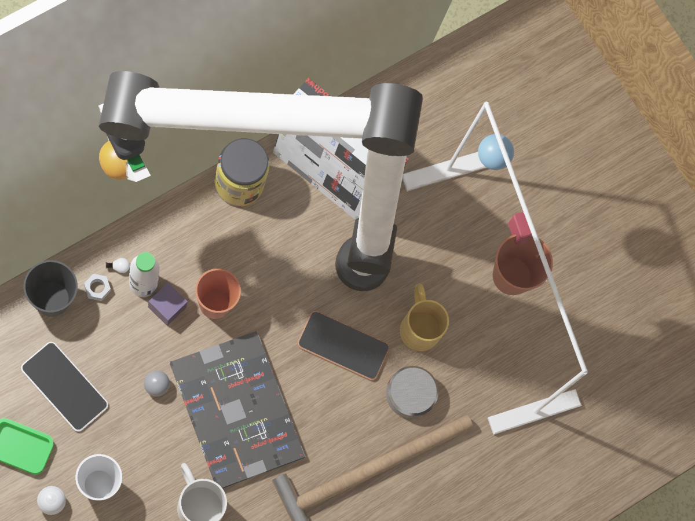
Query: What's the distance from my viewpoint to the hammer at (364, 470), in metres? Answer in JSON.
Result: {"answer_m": 3.19}
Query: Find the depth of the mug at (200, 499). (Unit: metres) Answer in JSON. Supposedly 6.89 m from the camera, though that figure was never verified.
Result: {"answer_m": 3.17}
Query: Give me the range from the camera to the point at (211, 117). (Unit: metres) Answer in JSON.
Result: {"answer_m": 2.65}
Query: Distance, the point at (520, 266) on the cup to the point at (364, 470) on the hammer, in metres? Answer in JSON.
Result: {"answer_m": 0.43}
